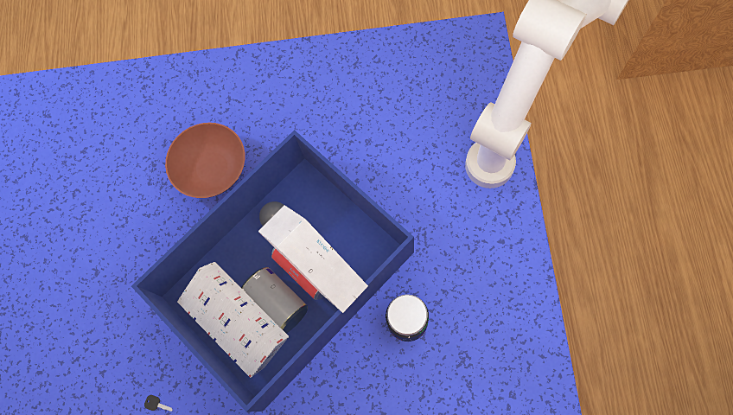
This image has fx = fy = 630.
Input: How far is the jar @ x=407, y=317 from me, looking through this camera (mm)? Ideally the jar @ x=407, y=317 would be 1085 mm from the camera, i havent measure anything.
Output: around 1072 mm
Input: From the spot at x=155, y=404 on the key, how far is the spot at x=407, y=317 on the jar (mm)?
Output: around 492 mm
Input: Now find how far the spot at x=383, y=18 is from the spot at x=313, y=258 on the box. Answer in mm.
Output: around 1519 mm
